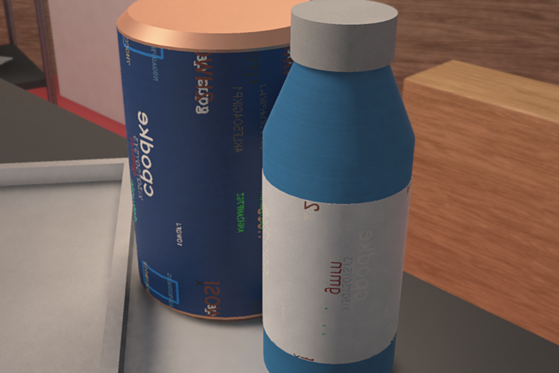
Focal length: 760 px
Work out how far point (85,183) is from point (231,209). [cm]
14.7 centimeters
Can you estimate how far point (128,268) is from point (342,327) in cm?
10.3 centimeters
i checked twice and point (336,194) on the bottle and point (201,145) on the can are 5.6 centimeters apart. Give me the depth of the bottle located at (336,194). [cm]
21.3 centimeters
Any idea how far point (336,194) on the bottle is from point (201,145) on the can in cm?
5.6 centimeters
